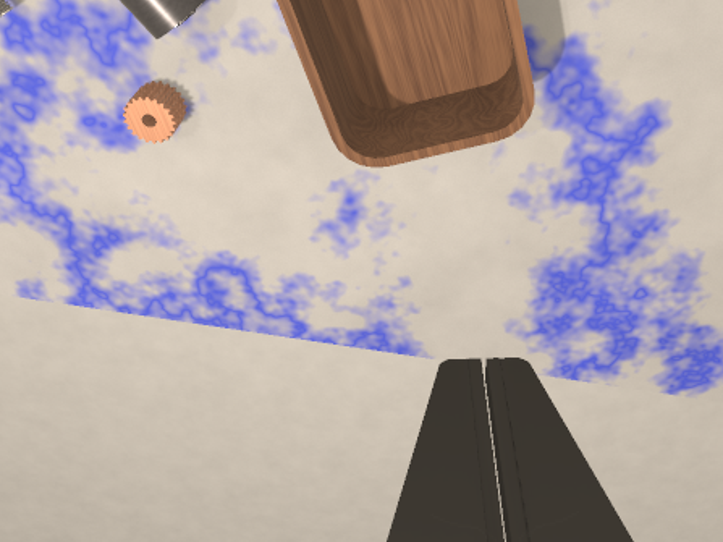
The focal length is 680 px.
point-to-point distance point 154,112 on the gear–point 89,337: 1.277 m
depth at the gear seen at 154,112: 0.341 m
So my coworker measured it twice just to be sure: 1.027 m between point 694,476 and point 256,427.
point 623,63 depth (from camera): 0.307 m
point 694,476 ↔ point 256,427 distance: 1.027 m
